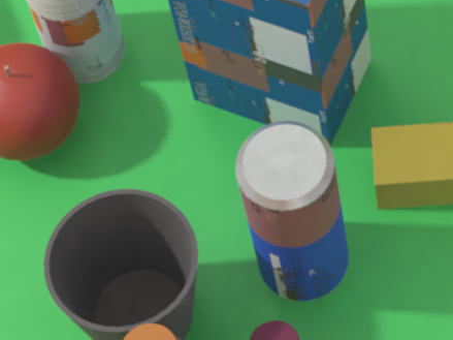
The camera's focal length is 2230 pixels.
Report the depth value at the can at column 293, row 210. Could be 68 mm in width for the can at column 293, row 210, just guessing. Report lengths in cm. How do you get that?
Physical size: about 5.2 cm
Opposite edges: (246, 219), (340, 203)
Size in the image = sqrt((340 - 246)^2 + (219 - 203)^2) = 95 px
Depth = focal length * physical size / size in the image = 2230 * 5.2 / 95 = 122.1 cm
